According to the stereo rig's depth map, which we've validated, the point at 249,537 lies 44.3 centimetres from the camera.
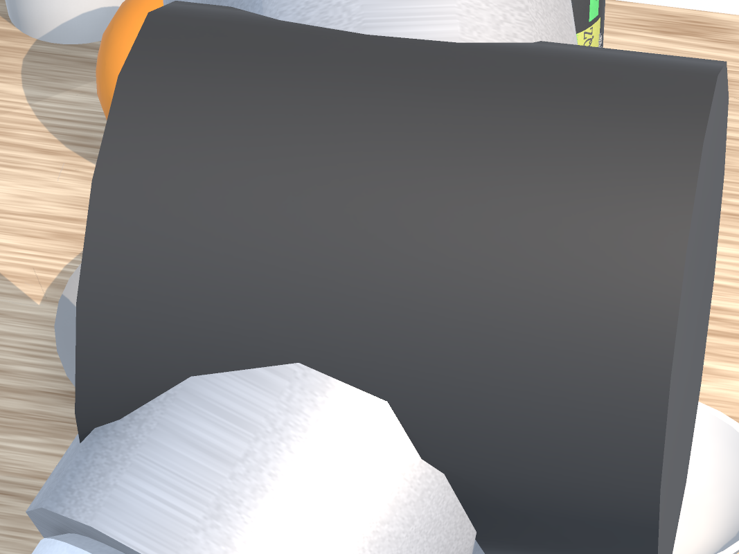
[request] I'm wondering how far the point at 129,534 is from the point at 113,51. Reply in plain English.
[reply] The point at 113,51 and the point at 129,534 are 59 centimetres apart.
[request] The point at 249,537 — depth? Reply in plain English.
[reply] The point at 249,537 has a depth from the camera of 44.3 centimetres.
